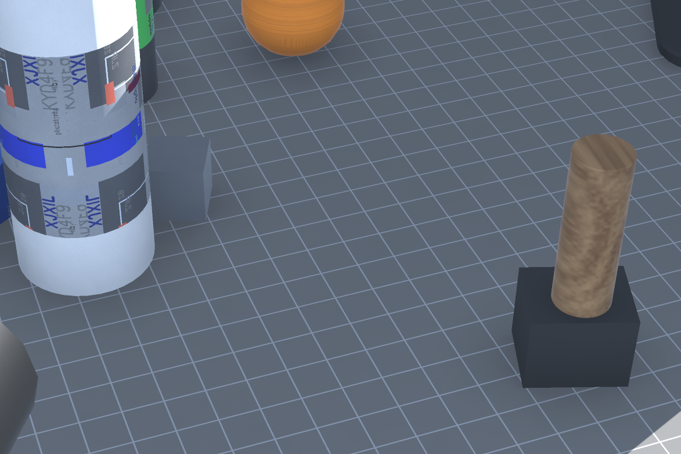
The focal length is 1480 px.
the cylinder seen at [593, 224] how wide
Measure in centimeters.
It measures about 2.8cm.

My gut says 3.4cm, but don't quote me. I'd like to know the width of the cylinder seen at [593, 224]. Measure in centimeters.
About 2.8cm.

